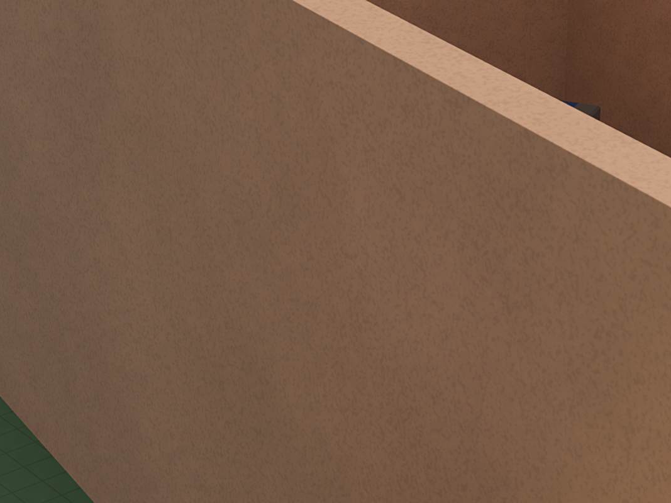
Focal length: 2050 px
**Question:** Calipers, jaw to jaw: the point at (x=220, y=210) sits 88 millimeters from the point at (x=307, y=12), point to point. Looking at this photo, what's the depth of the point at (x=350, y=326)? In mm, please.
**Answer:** About 511 millimeters.

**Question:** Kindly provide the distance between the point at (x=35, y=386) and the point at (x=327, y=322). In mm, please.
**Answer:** About 249 millimeters.

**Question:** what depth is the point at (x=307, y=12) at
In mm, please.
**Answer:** About 496 millimeters.

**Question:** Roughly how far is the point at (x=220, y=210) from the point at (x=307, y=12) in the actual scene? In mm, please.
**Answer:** 88 millimeters.

